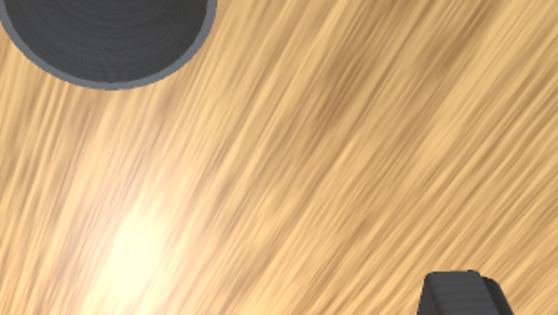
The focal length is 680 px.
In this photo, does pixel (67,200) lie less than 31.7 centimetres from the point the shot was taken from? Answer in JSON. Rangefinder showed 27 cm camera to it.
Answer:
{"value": true}
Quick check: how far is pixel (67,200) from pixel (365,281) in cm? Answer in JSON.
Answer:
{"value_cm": 13.9}
